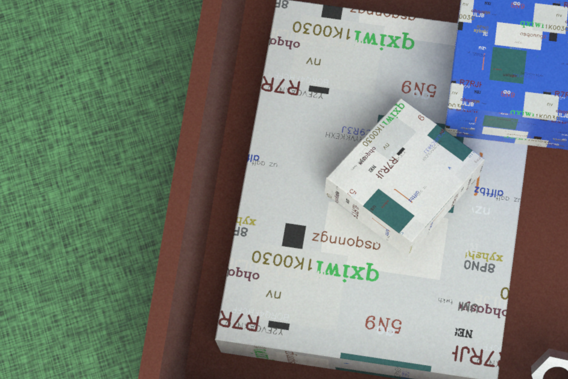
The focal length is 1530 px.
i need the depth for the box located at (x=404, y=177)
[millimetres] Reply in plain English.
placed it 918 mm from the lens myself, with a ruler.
Using the given value, 918 mm.

